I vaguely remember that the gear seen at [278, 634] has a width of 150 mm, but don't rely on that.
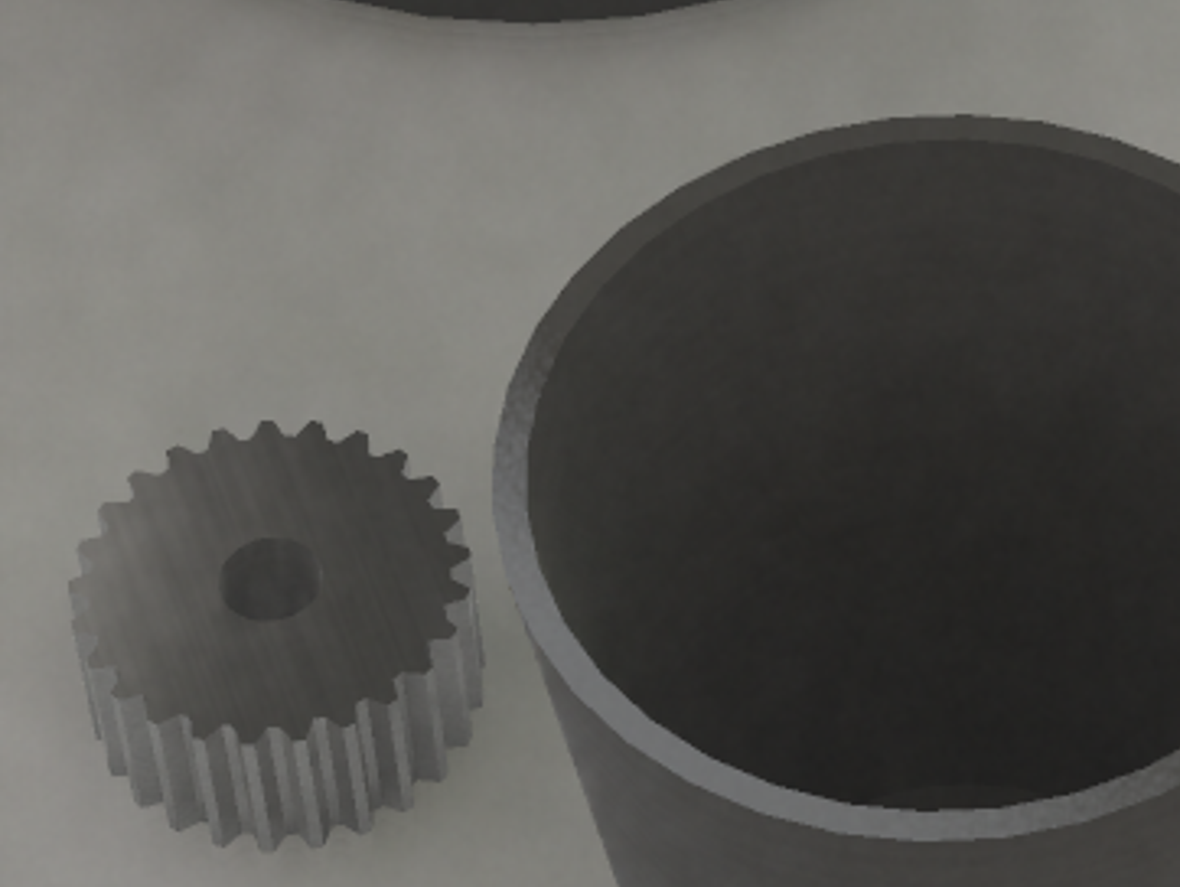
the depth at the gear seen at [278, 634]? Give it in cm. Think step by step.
Real size ≈ 4.0 cm
Edges: (80, 662), (478, 609)
Size in pixels = √((478 − 80)² + (662 − 609)²) = 402 px
Focal length ≈ 6220 px
Depth = focal length × real size ÷ size in pixels = 6220 × 4.0 ÷ 402 = 61.9 cm
